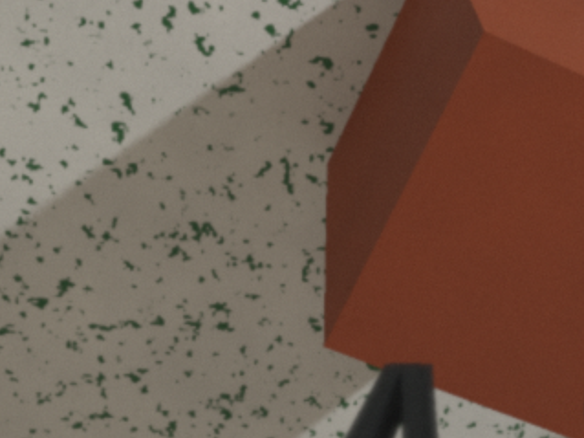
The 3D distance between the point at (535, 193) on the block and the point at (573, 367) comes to 0.034 m.
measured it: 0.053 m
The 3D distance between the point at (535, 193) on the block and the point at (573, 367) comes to 0.053 m.
